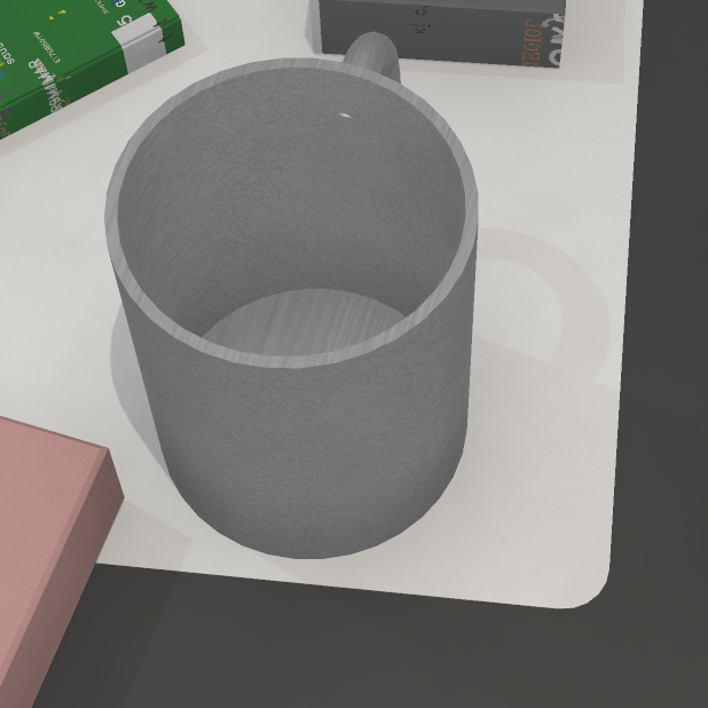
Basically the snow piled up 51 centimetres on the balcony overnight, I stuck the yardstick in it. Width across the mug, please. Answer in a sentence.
That'd be about 8.4 centimetres.
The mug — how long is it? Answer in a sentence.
That's around 13.3 centimetres.
